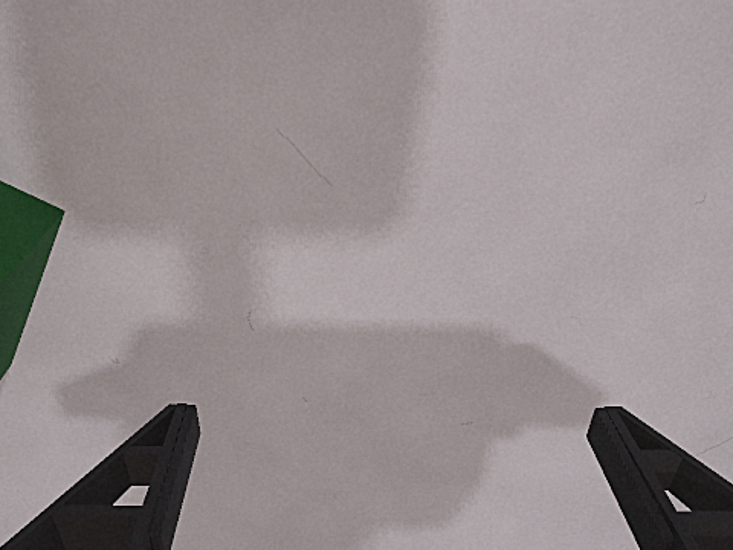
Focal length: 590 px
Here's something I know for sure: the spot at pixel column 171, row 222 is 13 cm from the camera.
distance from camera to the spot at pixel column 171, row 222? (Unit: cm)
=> 13 cm
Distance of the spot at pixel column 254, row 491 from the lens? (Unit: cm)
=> 18 cm
